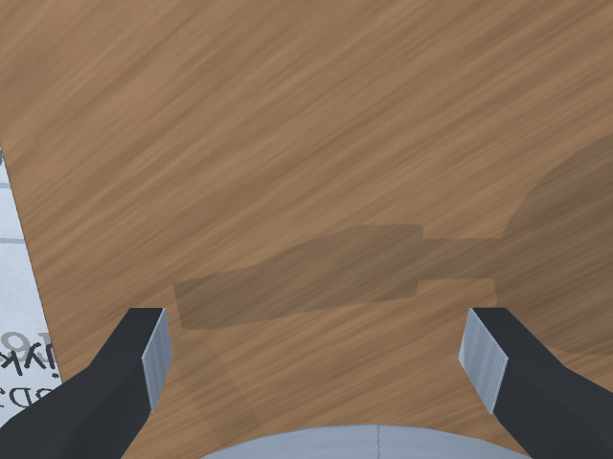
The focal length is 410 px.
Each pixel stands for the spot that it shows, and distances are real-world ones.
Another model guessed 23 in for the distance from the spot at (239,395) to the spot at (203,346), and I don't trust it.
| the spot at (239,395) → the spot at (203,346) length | 1 in |
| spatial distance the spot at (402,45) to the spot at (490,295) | 3.1 in |
